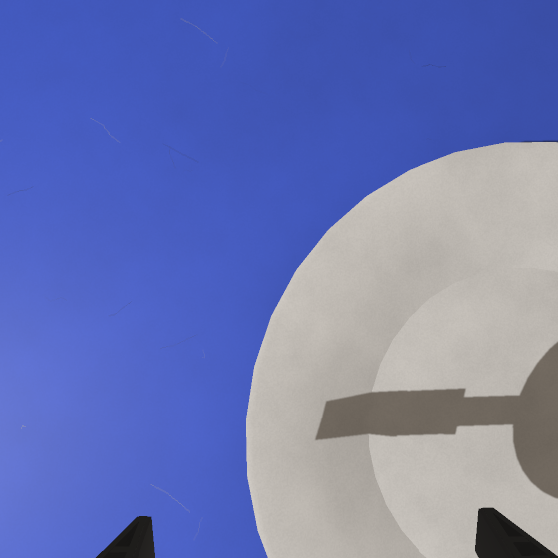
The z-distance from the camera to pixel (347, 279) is 20 centimeters.
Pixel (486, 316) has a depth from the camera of 21.1 centimeters.
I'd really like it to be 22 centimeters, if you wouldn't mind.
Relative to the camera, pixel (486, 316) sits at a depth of 21.1 centimeters.
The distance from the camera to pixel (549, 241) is 21 centimeters.
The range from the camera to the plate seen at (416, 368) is 20.8 centimeters.
